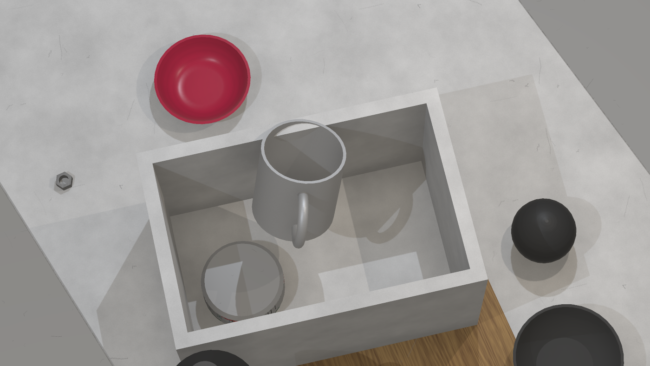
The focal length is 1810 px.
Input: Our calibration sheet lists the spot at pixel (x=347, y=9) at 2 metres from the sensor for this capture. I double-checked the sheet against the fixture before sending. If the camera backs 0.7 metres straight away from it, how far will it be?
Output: 2.7 metres.
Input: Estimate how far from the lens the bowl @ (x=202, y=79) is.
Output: Approx. 1.97 metres.
